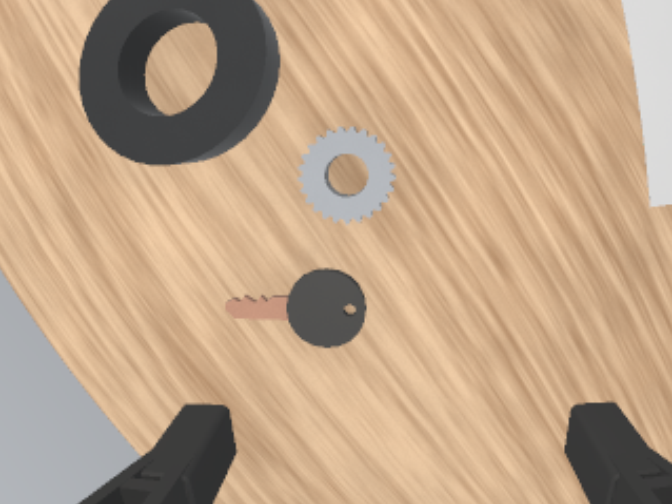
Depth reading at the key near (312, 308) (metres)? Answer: 0.169 m
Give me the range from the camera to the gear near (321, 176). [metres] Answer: 0.155 m
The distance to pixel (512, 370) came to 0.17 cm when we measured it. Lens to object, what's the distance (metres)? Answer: Roughly 0.17 m. The 0.17 cm figure must have the wrong number or unit.
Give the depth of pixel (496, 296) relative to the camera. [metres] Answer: 0.166 m
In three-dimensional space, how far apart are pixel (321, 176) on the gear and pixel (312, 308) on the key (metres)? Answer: 0.043 m
